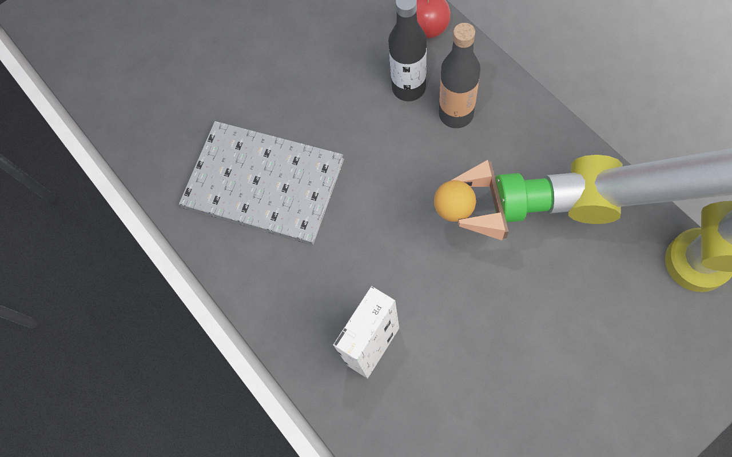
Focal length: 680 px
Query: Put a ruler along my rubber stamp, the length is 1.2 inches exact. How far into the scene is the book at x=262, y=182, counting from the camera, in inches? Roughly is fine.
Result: approx. 45 inches
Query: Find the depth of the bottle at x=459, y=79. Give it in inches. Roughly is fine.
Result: approx. 40 inches
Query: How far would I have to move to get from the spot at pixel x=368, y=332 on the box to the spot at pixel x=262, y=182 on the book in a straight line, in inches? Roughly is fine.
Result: approx. 15 inches
